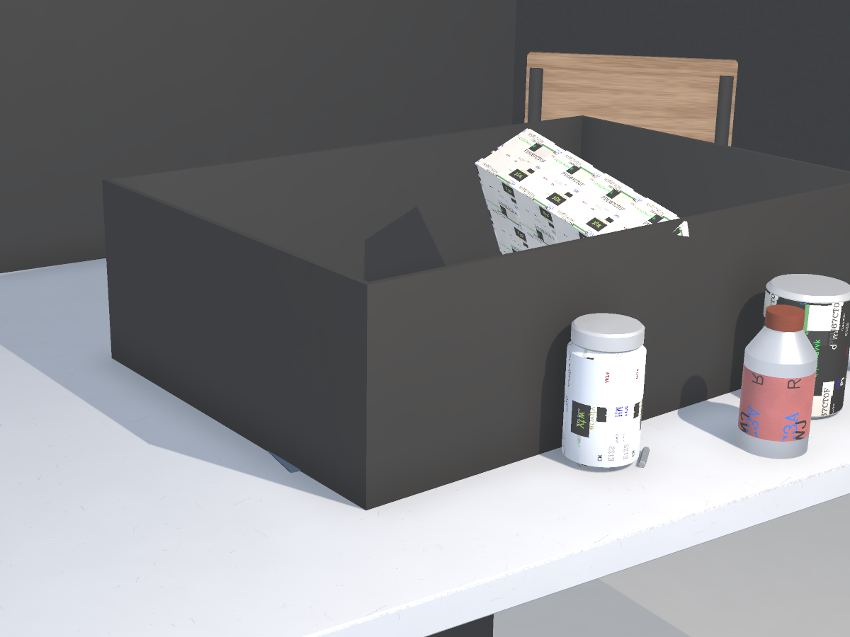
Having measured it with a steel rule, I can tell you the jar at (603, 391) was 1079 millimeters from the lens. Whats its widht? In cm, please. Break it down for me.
Depth ≈ 107.9 cm (given)
Edge pixels: (564, 389), (643, 394)
Apparent span = sqrt((643 - 564)^2 + (394 - 389)^2) = 79 px
Focal length ≈ 1410 px
Physical span = depth * apparent span / focal length = 107.9 * 79 / 1410 = 6.0 cm
